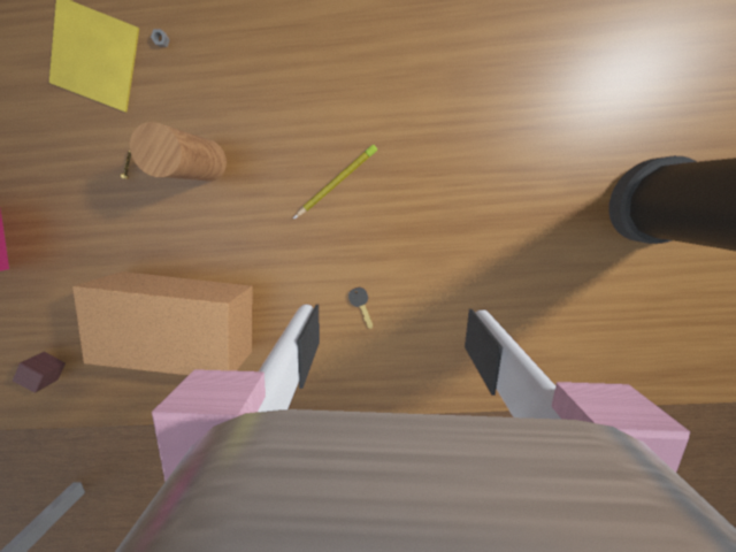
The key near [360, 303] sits 377 mm from the camera.
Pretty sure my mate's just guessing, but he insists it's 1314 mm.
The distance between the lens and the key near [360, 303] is 377 mm.
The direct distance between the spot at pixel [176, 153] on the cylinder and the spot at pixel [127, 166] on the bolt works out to 130 mm.
